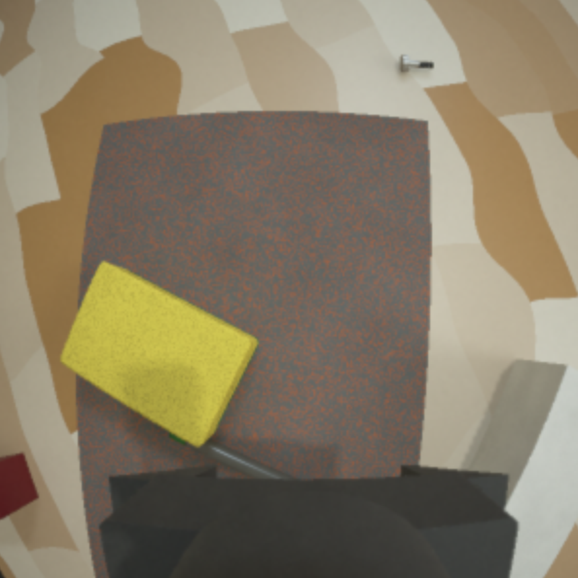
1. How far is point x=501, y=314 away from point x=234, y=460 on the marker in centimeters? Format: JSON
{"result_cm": 20.6}
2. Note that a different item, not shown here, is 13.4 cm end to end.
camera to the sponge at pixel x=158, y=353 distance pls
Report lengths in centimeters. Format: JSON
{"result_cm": 22.6}
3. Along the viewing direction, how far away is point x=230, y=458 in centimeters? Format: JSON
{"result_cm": 24.2}
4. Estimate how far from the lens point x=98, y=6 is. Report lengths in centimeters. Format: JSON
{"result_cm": 31.2}
